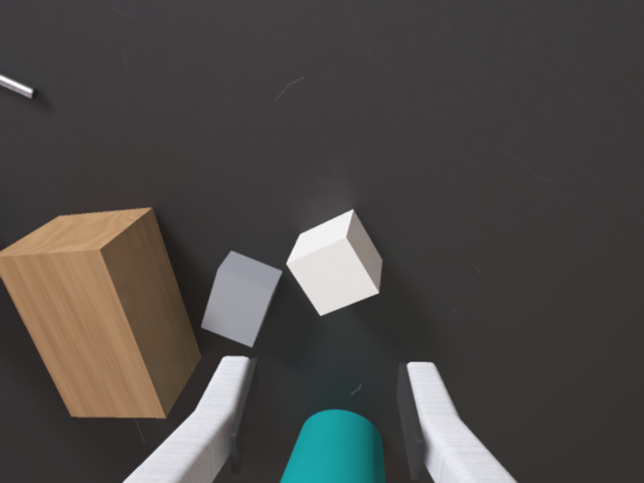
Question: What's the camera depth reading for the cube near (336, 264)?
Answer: 20.5 cm

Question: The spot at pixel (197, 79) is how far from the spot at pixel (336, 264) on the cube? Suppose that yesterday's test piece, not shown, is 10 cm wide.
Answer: 10.1 cm

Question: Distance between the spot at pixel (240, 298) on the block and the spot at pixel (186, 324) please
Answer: 5.3 cm

